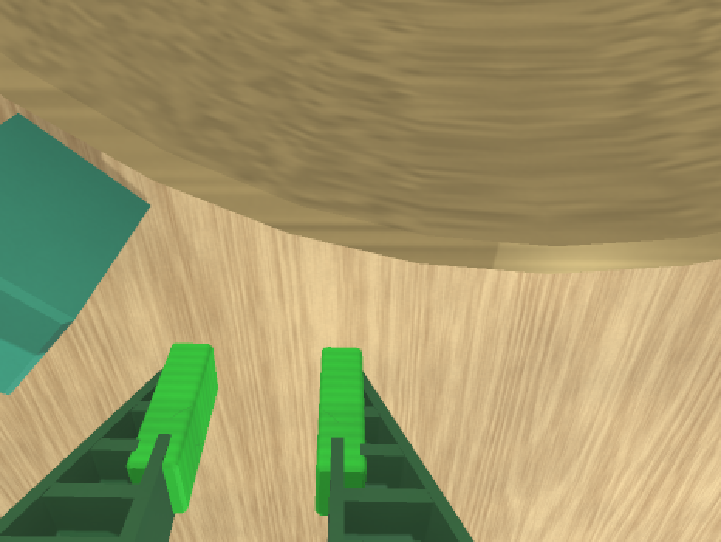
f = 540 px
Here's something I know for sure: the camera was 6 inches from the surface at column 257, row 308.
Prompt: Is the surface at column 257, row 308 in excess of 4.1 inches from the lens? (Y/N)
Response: Y

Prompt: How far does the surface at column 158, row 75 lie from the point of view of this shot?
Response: The depth is 2.3 inches.

